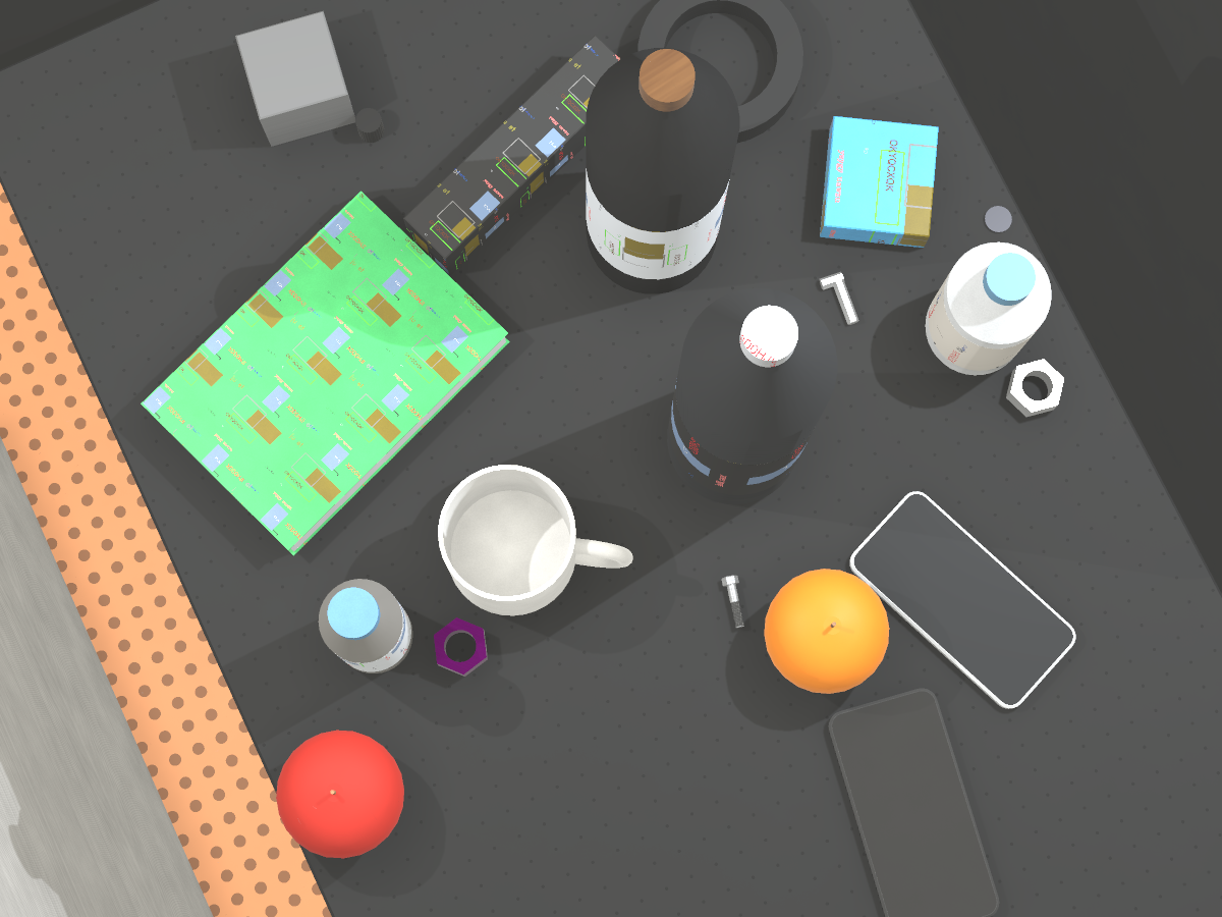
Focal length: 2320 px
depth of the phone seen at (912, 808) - 1.48 metres
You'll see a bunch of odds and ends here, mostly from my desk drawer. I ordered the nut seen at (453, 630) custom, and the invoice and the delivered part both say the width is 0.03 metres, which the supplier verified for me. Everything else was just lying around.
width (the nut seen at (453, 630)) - 0.03 metres
